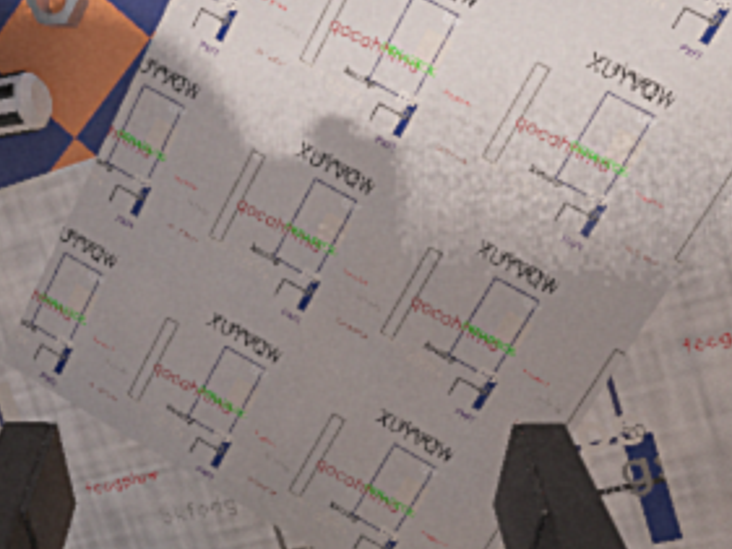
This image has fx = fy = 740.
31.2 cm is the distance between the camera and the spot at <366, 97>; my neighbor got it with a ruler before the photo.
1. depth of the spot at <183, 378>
34.3 cm
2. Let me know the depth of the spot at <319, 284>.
32.9 cm
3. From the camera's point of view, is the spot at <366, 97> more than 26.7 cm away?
yes
